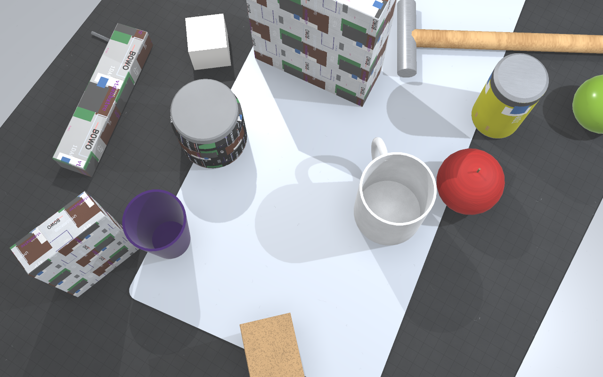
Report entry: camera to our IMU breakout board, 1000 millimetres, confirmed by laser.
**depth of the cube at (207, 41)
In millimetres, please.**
900 millimetres

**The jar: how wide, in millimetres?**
87 millimetres

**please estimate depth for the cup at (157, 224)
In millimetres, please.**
865 millimetres

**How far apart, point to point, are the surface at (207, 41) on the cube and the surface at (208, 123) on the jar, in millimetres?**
148 millimetres

